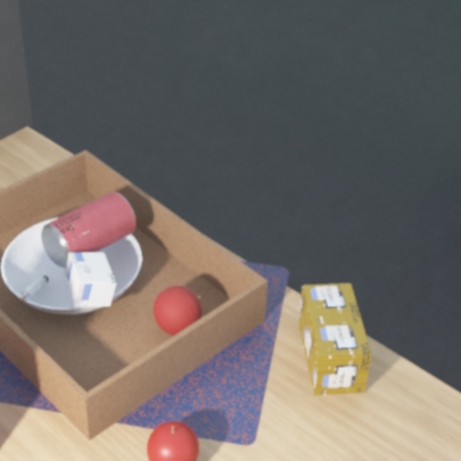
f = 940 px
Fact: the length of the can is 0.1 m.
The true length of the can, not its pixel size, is 0.1 m.
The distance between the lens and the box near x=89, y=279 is 0.93 m.
